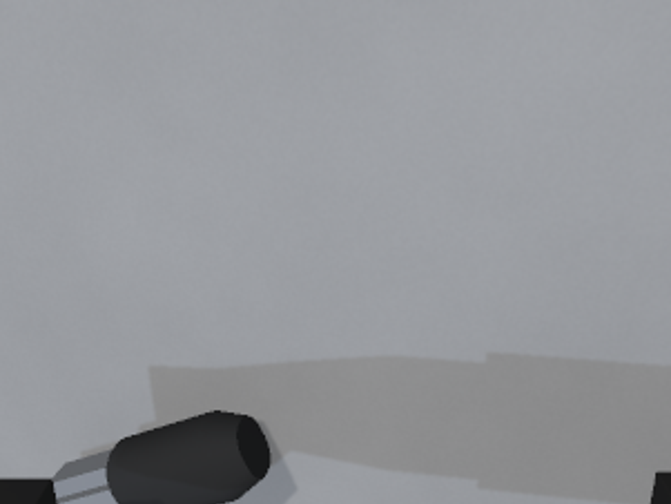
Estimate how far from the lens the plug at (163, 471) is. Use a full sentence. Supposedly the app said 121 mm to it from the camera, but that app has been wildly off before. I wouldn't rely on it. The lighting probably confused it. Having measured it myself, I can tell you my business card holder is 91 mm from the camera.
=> Relative to the camera, the plug at (163, 471) sits at a depth of 123 mm.
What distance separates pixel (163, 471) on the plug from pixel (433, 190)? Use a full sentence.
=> Between pixel (163, 471) on the plug and pixel (433, 190), the distance is 65 mm.
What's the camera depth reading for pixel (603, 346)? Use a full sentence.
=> The depth at pixel (603, 346) is 114 mm.
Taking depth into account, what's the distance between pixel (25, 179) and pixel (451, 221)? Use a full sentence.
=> In the real scene, pixel (25, 179) and pixel (451, 221) are separated by 71 mm, point to point.
